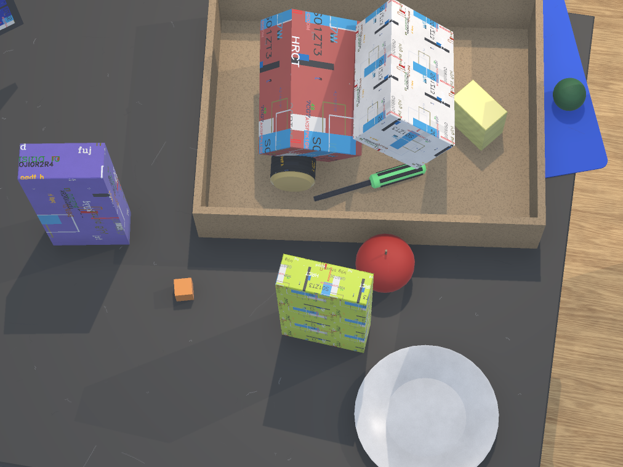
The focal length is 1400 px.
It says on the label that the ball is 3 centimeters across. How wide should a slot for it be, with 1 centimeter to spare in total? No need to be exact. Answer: Going by the figure you gave, it's 4 centimeters.
